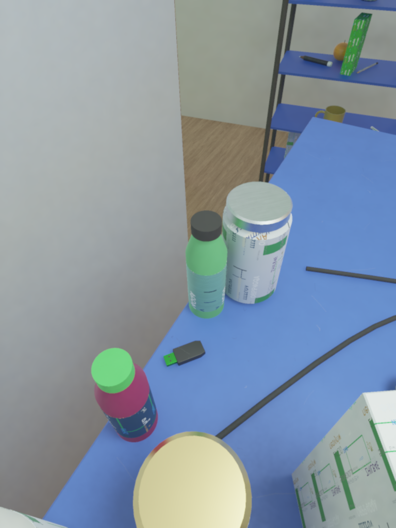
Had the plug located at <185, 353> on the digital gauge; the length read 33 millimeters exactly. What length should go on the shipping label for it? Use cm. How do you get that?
Real size = 3.3 cm (given)
No estimate is needed, so the answer is 3.3 cm.
